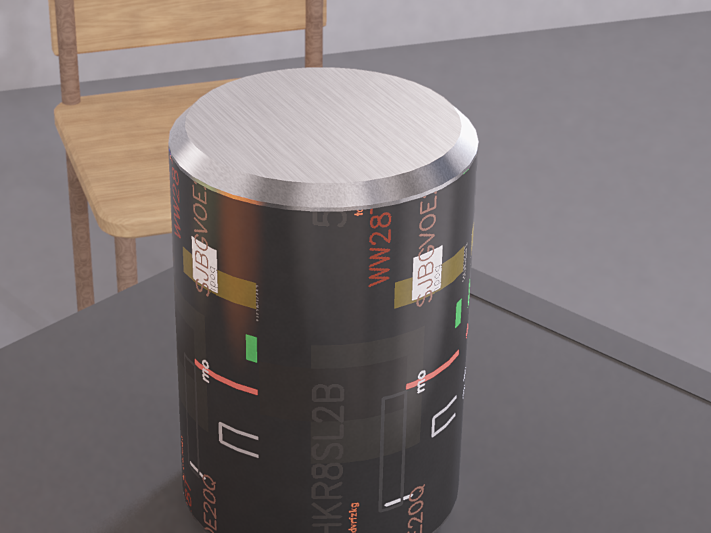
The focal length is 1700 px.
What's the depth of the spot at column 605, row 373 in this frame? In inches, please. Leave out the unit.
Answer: 20.3
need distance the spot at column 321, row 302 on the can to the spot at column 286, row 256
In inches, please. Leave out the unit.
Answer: 0.6
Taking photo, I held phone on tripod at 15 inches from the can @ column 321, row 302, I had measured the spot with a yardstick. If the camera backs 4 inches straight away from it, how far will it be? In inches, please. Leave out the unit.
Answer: 19
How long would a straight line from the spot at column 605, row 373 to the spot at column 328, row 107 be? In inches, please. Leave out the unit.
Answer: 5.7
